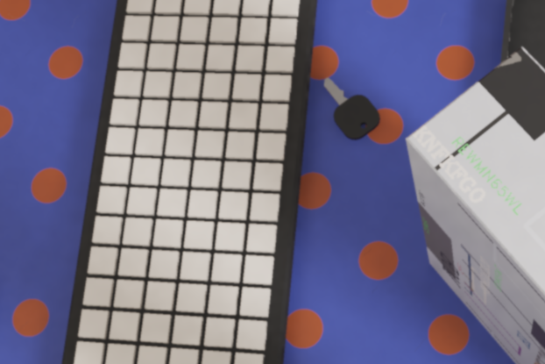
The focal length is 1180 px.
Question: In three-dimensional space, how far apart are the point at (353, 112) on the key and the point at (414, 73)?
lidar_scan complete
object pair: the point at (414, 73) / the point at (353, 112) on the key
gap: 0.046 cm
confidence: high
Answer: It looks closer to 0.046 metres, so I'd double-check that 0.046 cm.

